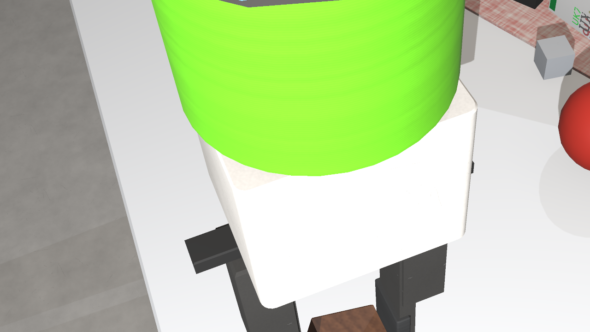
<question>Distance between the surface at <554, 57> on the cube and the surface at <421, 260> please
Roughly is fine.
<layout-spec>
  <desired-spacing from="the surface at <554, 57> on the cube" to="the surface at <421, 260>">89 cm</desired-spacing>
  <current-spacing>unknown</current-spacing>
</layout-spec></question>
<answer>Close to 35 cm.</answer>
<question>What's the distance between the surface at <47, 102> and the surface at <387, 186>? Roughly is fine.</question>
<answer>I'd say 156 cm.</answer>
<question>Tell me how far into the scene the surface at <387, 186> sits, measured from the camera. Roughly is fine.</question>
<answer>22 cm from the camera.</answer>
